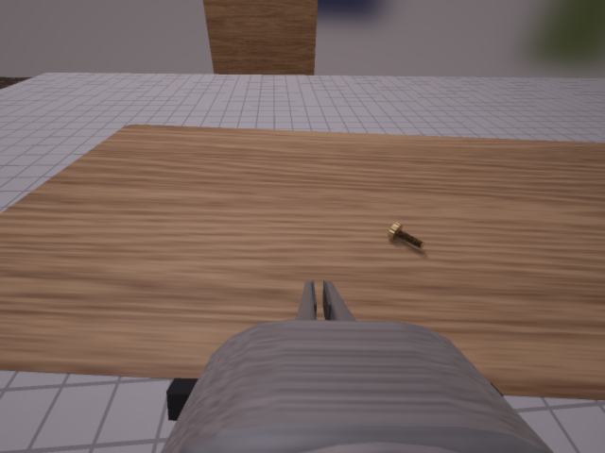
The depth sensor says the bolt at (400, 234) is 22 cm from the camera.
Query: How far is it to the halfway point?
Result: 11 cm
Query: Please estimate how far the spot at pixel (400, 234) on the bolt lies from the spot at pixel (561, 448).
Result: 13.6 cm
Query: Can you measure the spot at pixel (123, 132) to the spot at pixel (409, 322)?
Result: 40.4 cm
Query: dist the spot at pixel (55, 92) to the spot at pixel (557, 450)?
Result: 74.2 cm
